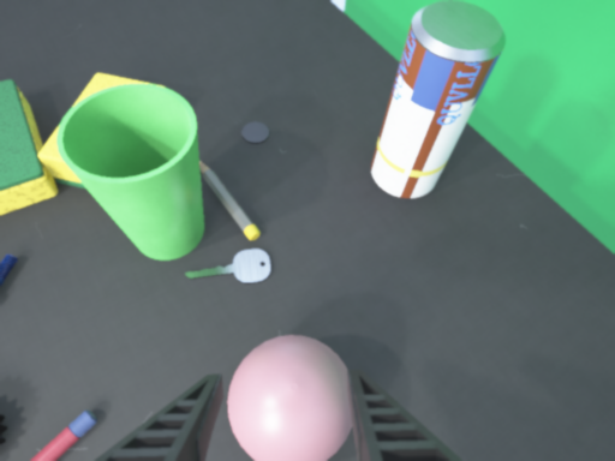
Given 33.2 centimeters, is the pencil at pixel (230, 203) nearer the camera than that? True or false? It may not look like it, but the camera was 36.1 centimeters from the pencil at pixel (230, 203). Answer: False
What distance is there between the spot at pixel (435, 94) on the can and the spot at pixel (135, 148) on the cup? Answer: Around 21 centimeters
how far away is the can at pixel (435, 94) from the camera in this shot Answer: Around 28.3 centimeters
